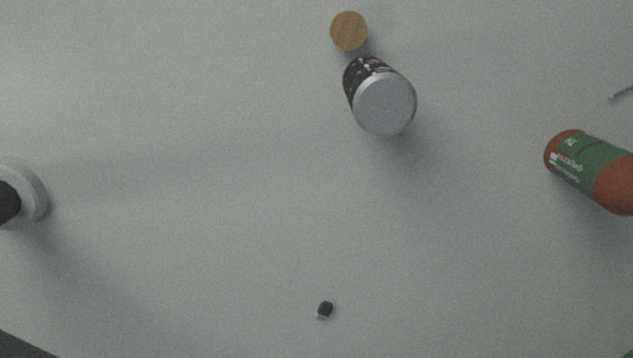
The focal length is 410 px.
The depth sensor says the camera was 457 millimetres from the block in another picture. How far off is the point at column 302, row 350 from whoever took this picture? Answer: Approximately 602 millimetres.
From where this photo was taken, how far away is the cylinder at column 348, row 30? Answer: Approximately 401 millimetres.
